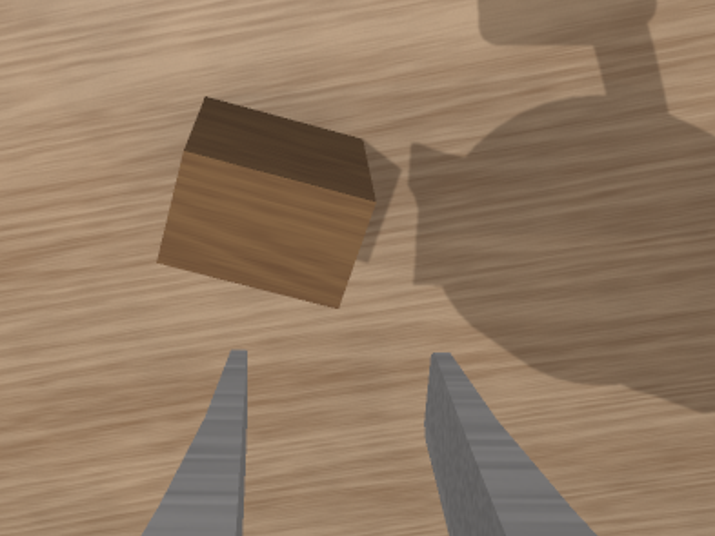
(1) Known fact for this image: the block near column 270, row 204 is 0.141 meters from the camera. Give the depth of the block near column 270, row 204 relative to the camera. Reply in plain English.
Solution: Depth: 0.141 meters.
